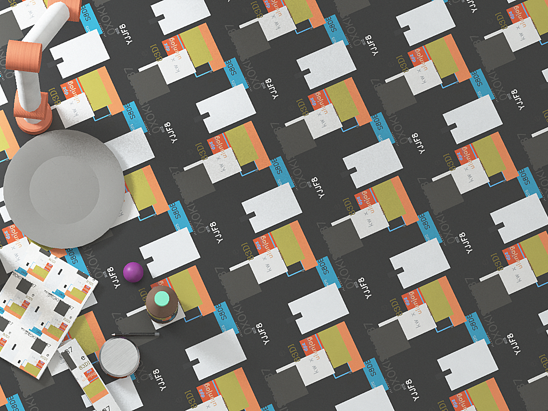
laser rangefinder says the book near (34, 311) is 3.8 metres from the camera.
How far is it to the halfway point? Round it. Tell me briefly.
It works out to 1.9 metres.
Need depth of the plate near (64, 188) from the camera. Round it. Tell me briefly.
3.8 metres from the camera.
